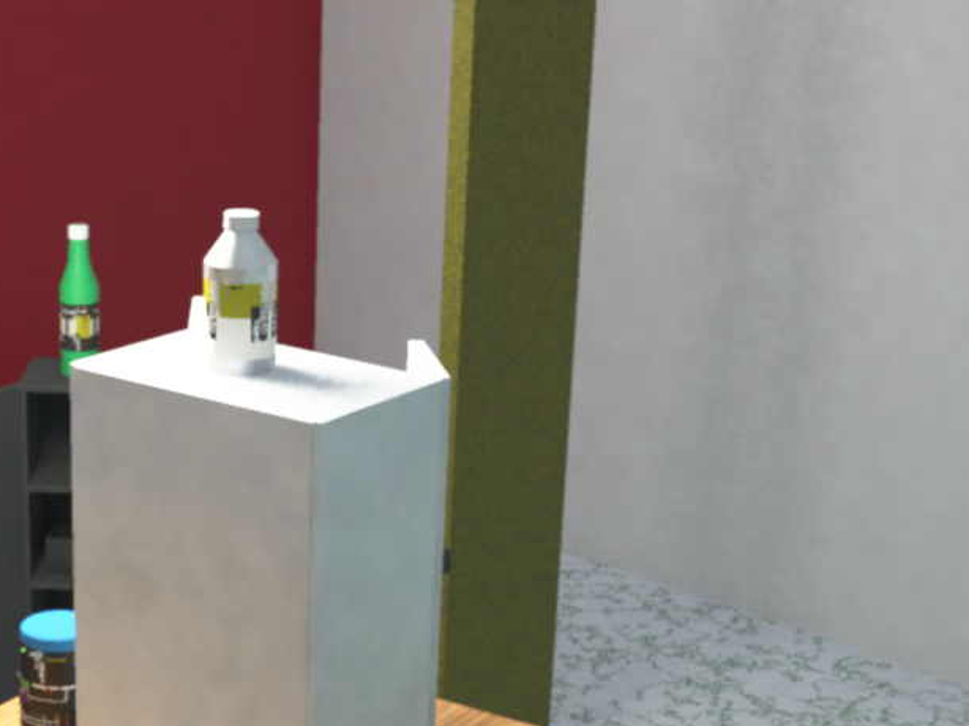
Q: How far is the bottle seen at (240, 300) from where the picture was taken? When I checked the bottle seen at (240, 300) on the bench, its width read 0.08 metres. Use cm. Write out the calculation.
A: Actual span = 8.0 cm, as given
Opposite edges: (206, 292), (277, 294)
Span in pixels = sqrt((277 - 206)^2 + (294 - 292)^2) = 71 px
Focal length: about 2040 px
Distance = focal length * actual span / span in pixels = 2040 * 8.0 / 71 = 229.9 cm
